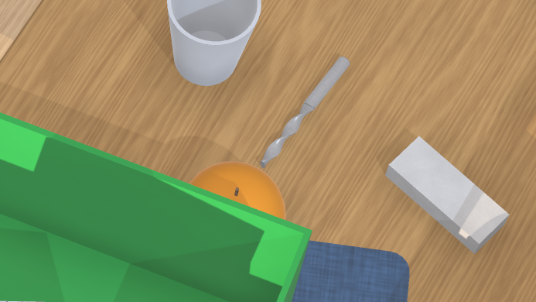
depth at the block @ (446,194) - 182 centimeters
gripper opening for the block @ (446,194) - 4 centimeters
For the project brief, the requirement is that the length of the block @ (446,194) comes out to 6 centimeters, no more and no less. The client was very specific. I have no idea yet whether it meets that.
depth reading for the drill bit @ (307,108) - 186 centimeters
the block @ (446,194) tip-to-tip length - 9 centimeters
